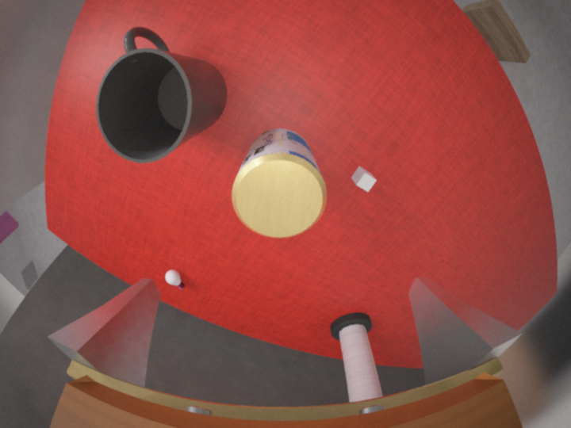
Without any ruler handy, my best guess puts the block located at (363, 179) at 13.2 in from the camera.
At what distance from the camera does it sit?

approximately 10.3 in

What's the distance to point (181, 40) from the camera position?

approximately 7.6 in

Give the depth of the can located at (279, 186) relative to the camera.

approximately 6.7 in

